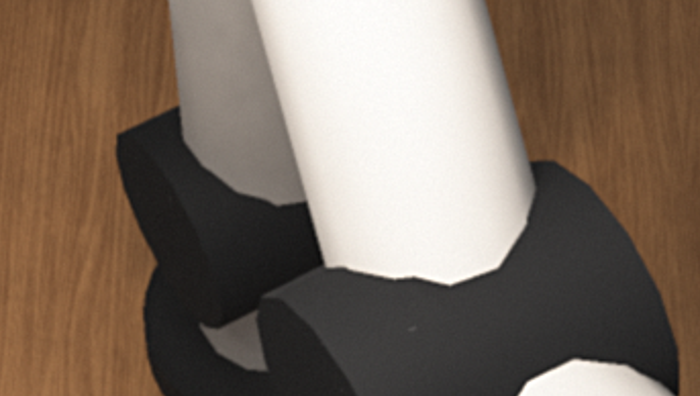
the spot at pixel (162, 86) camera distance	1398 millimetres
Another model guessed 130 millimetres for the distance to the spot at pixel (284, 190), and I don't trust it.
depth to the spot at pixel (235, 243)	1118 millimetres
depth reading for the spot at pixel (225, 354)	1253 millimetres
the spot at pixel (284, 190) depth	1116 millimetres
